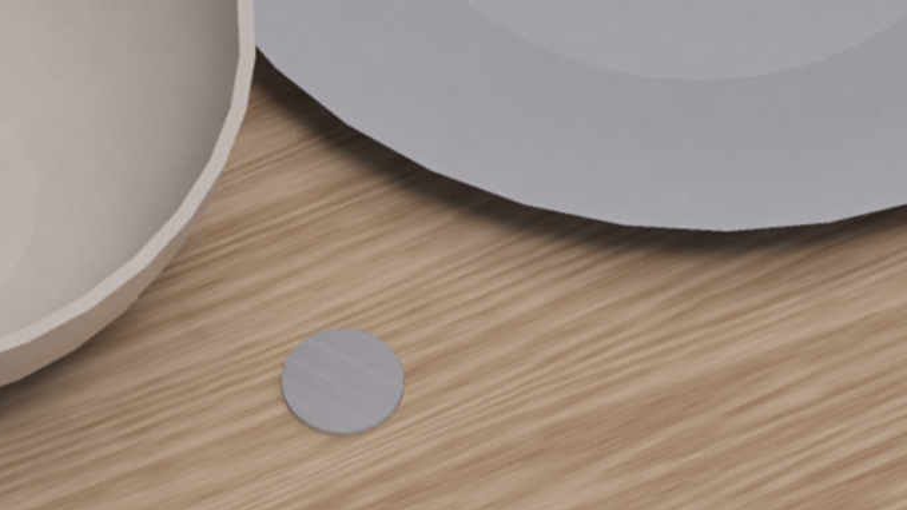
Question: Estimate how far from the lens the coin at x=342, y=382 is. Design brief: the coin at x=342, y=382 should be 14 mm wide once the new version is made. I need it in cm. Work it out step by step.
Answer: Physical span ≈ 2.5 cm
Endpoints: (281, 383), (404, 383)
Span in the image = 404 − 281 = 123 px
Focal length ≈ 3570 px
Depth = focal length × physical span ÷ span in the image = 3570 × 2.5 ÷ 123 = 72.6 cm
